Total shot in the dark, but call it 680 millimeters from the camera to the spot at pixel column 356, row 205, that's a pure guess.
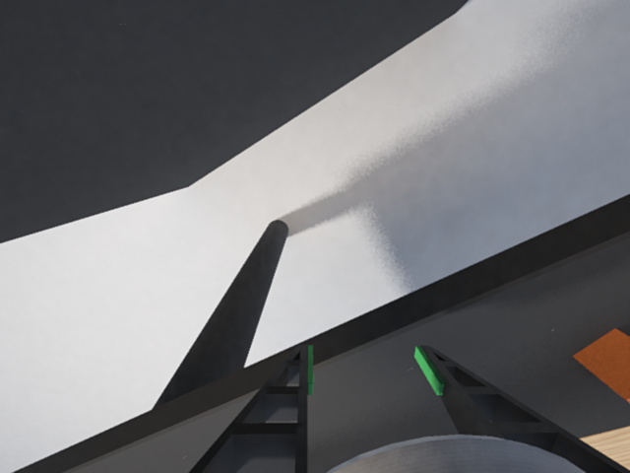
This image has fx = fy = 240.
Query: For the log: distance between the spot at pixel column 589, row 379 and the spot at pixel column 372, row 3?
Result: About 461 millimeters.
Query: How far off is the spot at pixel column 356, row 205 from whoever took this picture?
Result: About 936 millimeters.
